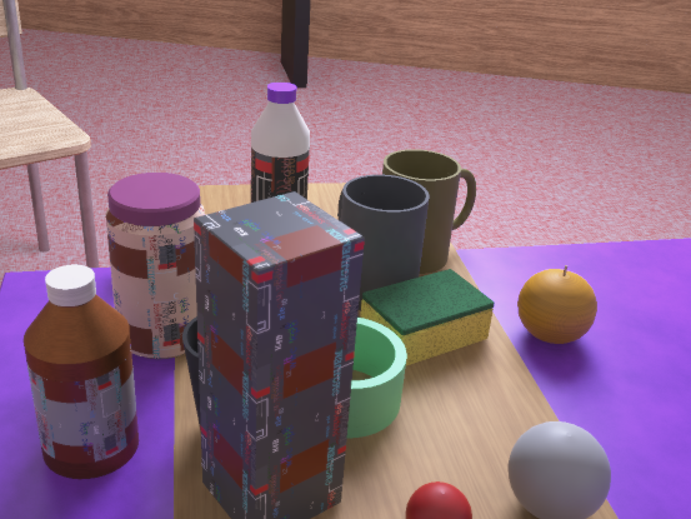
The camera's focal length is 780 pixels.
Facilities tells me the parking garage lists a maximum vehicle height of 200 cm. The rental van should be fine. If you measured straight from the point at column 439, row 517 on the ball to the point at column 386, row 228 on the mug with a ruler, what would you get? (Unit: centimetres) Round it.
28
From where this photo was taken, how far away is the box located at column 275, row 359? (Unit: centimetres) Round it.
43
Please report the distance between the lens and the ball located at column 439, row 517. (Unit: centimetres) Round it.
49
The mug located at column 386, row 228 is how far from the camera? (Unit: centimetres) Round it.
70
